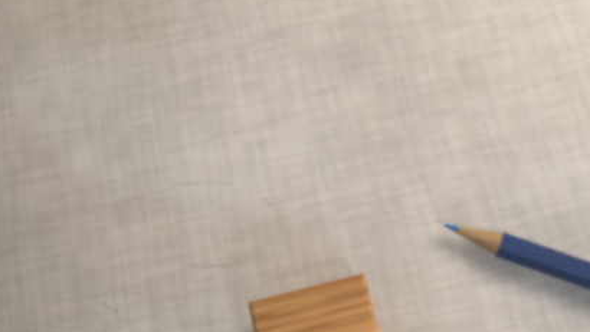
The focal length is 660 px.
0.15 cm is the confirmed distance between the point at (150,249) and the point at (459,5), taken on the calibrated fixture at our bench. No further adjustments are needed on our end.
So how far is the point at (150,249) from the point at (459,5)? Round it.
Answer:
It looks closer to 0.15 metres, so I'd double-check that 0.15 cm.
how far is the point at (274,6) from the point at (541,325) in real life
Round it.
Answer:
Around 0.15 metres.
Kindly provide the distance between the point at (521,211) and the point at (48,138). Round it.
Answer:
Around 0.18 metres.
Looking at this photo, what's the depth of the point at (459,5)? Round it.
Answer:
Around 0.25 metres.
